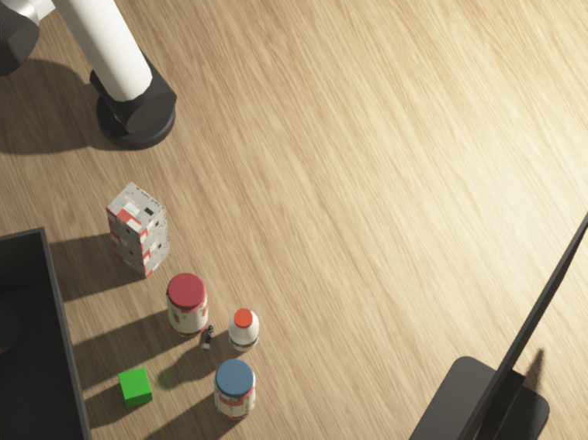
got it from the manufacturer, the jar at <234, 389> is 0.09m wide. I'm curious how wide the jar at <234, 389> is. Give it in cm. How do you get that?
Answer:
True size = 9.0 cm (your figure)
No estimate is needed, so the answer is 9.0 cm.
